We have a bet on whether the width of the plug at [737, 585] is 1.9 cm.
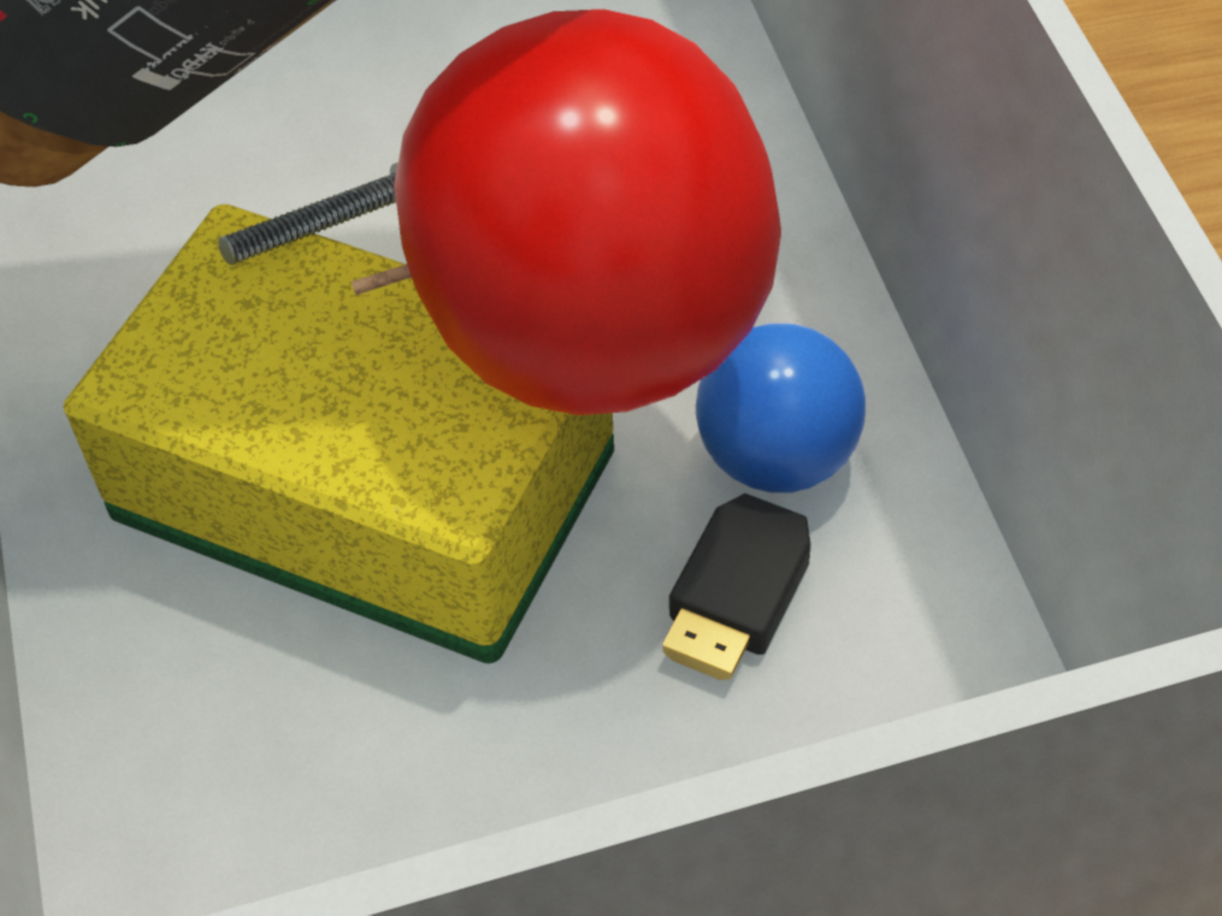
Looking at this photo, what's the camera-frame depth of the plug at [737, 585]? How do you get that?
Physical span ≈ 2.1 cm
Opposite edges: (687, 562), (785, 611)
Apparent span = √((785 − 687)² + (611 − 562)²) = 110 px
Focal length ≈ 1980 px
Depth = focal length × physical span ÷ apparent span = 1980 × 2.1 ÷ 110 = 37.8 cm
